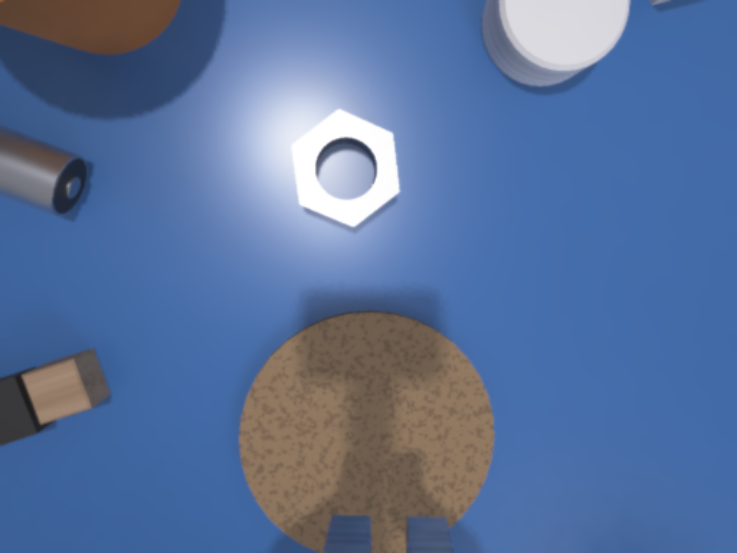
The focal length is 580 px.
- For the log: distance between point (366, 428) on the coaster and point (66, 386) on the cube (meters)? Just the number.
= 0.1
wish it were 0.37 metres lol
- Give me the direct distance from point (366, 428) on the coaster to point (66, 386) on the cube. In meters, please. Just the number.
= 0.1
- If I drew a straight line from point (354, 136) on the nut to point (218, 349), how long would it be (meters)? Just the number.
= 0.088
